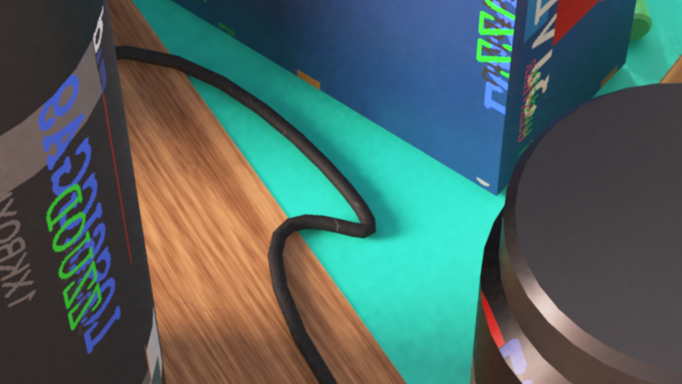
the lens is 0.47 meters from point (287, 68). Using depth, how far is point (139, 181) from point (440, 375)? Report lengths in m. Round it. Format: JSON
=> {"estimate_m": 0.1}
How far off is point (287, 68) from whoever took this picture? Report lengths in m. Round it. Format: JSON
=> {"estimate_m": 0.47}
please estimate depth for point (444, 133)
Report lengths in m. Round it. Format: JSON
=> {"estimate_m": 0.44}
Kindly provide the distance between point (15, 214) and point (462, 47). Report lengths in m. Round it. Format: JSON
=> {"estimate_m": 0.17}
